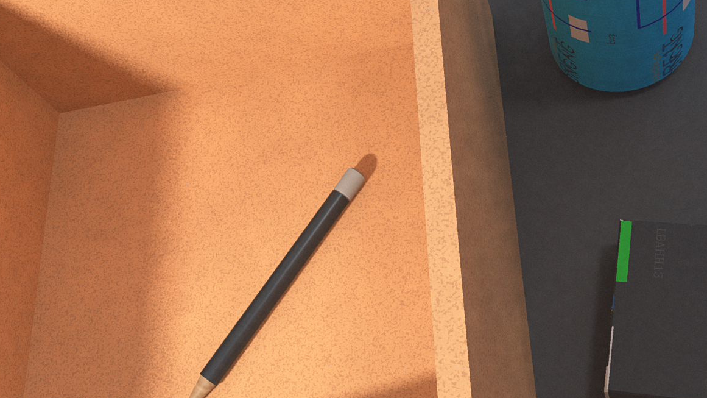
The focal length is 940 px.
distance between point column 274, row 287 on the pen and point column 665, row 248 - 17.5 centimeters
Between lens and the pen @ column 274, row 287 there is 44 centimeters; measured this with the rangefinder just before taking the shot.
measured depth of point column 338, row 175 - 46.6 centimeters
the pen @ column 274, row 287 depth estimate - 44 centimeters
